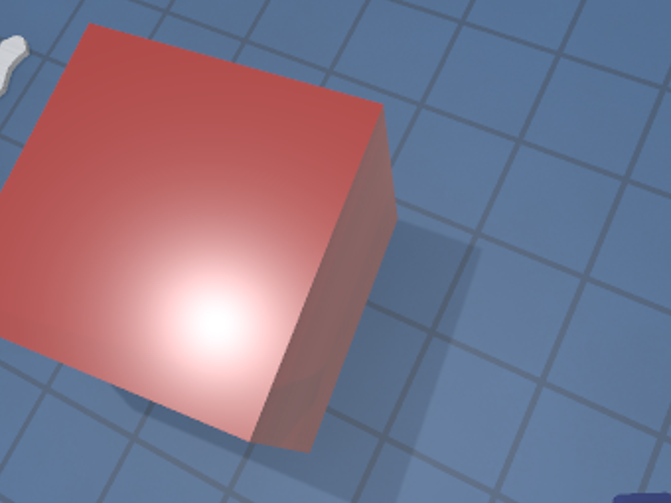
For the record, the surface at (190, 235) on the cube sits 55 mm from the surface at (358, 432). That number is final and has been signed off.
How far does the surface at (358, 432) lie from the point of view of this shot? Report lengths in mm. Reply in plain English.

132 mm.

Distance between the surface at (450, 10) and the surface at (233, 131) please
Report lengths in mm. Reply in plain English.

It comes to 75 mm.

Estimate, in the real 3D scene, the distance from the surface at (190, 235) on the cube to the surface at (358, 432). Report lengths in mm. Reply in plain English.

I get 55 mm.

